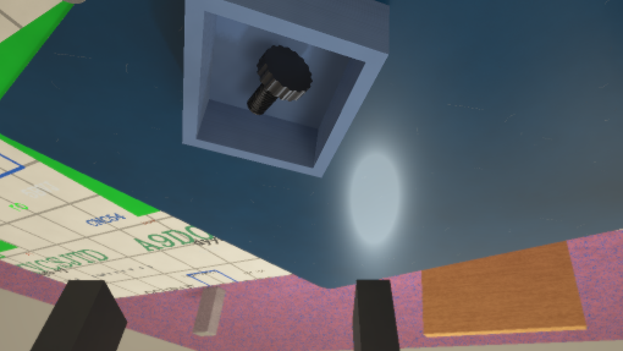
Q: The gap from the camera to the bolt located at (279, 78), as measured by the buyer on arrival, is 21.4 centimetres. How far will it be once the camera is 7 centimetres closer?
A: 14.4 centimetres
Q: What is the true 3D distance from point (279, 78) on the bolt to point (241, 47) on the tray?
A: 3.5 centimetres
